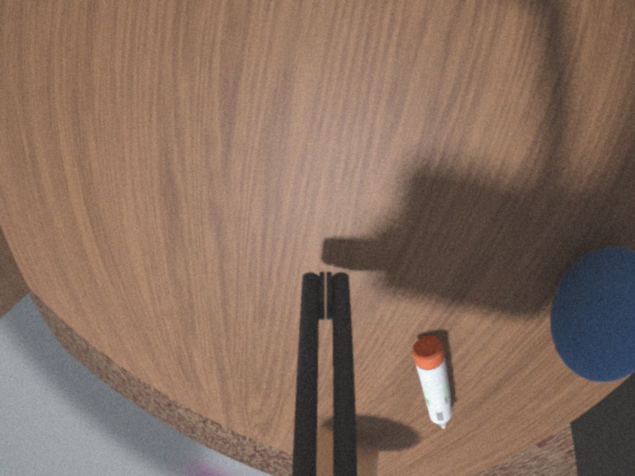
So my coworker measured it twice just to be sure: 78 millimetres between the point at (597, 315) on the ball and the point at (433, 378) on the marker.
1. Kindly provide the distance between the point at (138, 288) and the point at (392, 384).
Around 171 millimetres
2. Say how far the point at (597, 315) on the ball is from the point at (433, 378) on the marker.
78 millimetres
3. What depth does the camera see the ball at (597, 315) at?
Around 55 millimetres
